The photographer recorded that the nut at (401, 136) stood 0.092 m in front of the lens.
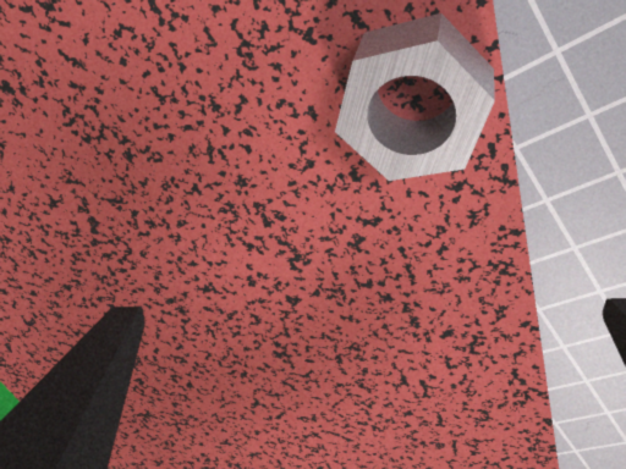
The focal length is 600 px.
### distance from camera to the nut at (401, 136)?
0.092 m

